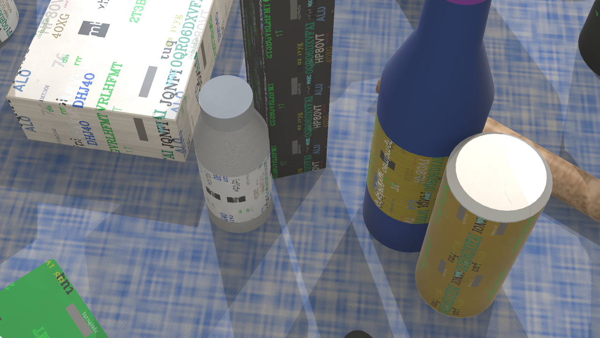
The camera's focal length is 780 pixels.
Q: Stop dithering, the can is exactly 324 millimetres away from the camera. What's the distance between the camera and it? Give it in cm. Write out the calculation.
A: Distance from the camera = 32.4 cm (your figure)
Answer: 32.4 cm
